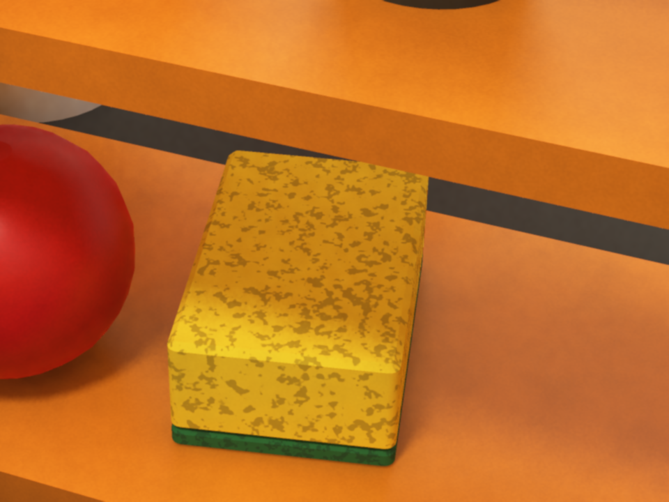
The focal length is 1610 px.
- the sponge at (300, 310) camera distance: 18.3 inches
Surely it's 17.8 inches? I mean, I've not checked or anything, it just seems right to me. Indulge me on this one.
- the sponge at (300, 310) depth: 18.3 inches
